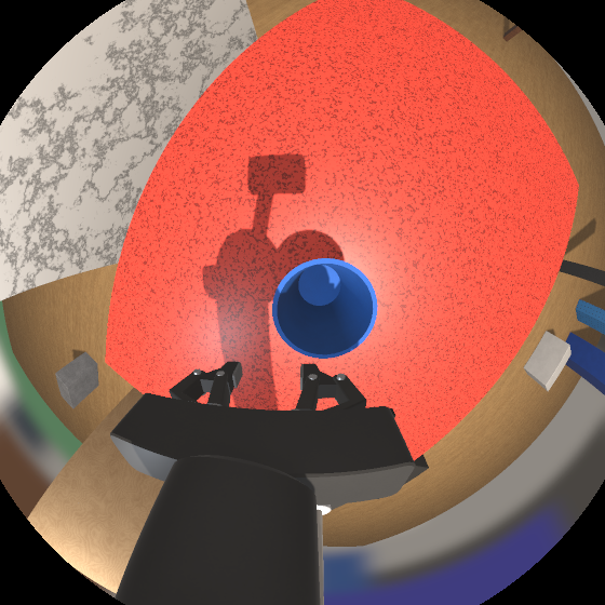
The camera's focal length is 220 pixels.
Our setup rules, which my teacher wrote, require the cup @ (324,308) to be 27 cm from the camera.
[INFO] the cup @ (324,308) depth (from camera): 20.2 cm.
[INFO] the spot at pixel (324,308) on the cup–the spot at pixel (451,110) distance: 28.2 cm.
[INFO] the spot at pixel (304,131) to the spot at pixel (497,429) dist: 261 cm.
